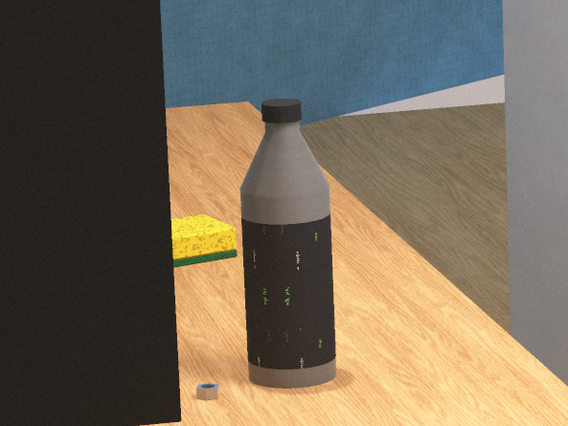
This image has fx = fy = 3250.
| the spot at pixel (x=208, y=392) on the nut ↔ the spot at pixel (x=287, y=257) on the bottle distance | 0.12 m |
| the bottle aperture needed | 0.07 m |
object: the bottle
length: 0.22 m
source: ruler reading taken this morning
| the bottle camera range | 2.44 m |
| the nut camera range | 2.44 m |
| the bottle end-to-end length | 0.22 m |
